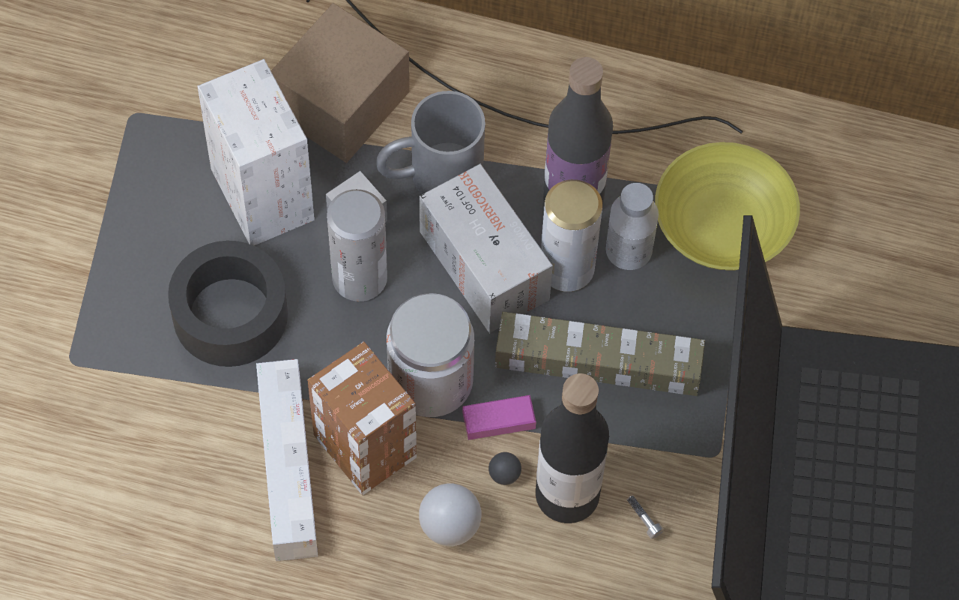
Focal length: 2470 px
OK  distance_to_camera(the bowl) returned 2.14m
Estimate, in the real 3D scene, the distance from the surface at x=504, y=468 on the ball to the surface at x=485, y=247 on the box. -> Straight-line distance, the surface at x=504, y=468 on the ball to the surface at x=485, y=247 on the box: 0.19m.
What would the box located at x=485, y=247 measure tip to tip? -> The true length of the box located at x=485, y=247, not its pixel size, is 0.13m.
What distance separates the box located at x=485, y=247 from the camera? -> Along the camera's viewing axis, the box located at x=485, y=247 is 2.05m out.
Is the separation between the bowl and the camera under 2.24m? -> Yes.
